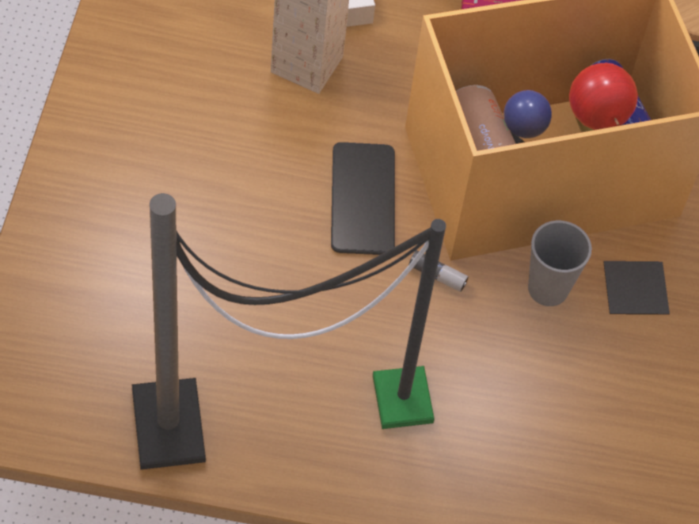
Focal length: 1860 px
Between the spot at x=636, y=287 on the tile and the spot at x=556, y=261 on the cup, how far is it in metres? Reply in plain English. They're about 0.1 meters apart.
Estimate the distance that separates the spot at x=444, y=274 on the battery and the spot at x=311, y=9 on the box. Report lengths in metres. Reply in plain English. That's roughly 0.35 meters.
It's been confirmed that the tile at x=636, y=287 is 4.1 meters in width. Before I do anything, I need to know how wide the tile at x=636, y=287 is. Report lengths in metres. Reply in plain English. 4.1 meters can't be right. It looks like about 0.07 meters.
